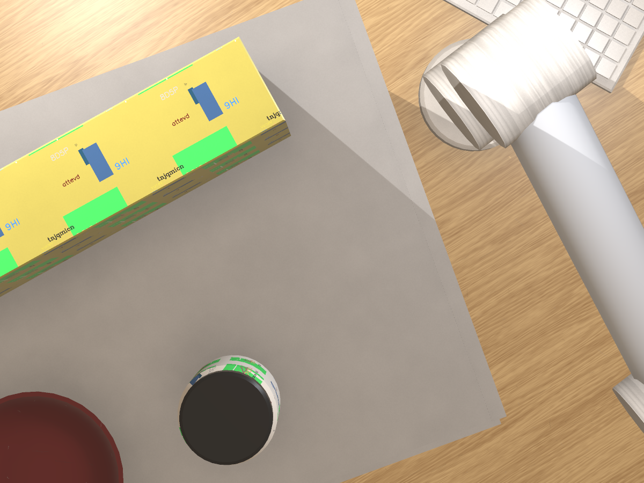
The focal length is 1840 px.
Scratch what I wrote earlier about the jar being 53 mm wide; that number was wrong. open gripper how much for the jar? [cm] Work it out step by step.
Distance from the camera ≈ 110.8 cm
Edges: (179, 399), (277, 420)
Size in the image = sqrt((277 - 179)^2 + (420 - 399)^2) = 100 px
Actual size = distance from the camera * size in the image / focal length = 110.8 * 100 / 1840 = 6.0 cm
